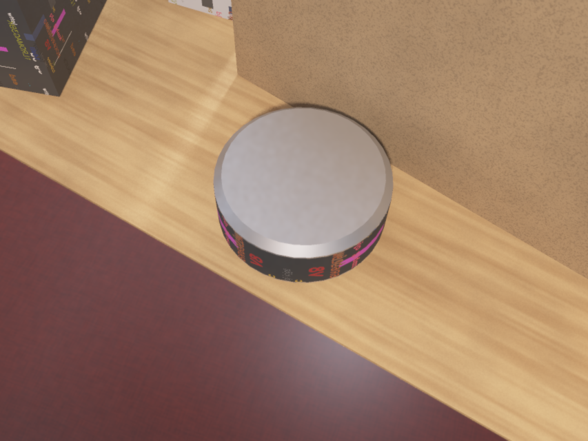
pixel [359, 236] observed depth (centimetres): 30
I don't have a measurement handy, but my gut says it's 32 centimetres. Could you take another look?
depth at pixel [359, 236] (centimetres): 30
